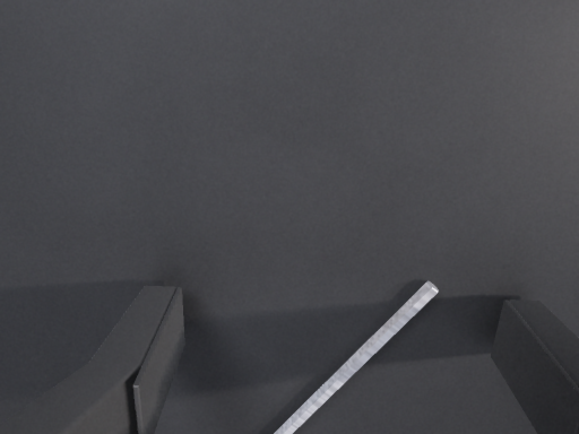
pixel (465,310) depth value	115 mm
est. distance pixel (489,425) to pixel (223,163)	102 mm
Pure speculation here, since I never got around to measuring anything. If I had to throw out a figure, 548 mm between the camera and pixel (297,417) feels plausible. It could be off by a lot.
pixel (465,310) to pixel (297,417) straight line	52 mm
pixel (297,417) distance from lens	124 mm
